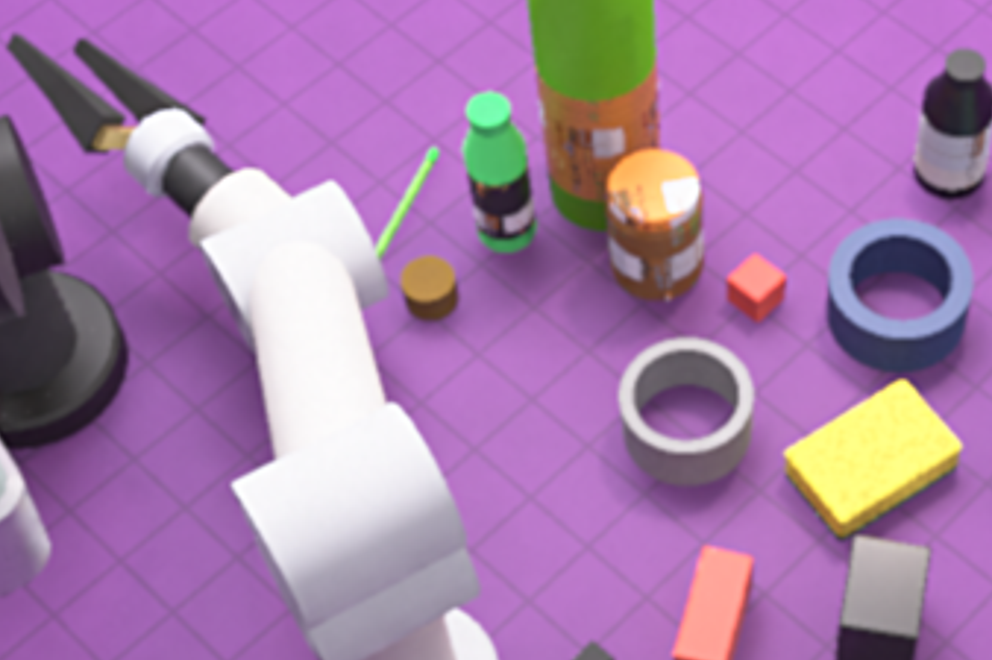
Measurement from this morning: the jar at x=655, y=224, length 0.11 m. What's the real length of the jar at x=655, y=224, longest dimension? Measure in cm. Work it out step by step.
Physical size: about 11.0 cm, as given
Answer: 11.0 cm
